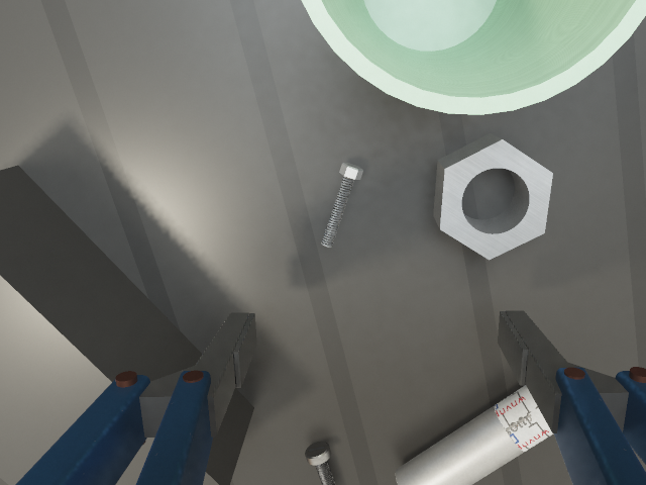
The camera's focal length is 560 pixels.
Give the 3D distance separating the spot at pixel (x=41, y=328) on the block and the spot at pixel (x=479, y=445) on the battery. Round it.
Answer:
6 inches
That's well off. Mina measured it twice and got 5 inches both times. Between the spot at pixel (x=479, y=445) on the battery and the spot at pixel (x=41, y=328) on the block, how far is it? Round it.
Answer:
5 inches
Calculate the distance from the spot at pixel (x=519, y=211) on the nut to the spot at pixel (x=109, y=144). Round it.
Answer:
5 inches
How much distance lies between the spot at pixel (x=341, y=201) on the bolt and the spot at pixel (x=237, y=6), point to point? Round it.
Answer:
2 inches
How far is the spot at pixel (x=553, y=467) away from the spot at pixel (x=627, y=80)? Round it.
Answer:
5 inches
